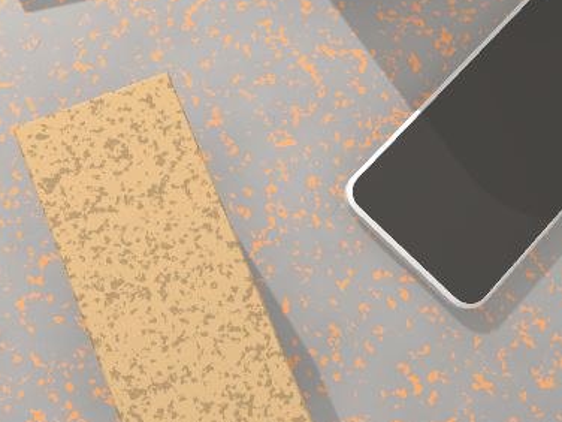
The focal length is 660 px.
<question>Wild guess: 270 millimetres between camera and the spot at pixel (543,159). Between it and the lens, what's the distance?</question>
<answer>305 millimetres.</answer>
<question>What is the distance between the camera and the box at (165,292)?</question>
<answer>Approximately 212 millimetres.</answer>
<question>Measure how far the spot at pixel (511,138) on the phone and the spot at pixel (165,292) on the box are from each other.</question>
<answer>I'd say 178 millimetres.</answer>
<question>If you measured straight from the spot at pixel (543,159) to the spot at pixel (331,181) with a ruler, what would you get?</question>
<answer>Roughly 94 millimetres in a straight line.</answer>
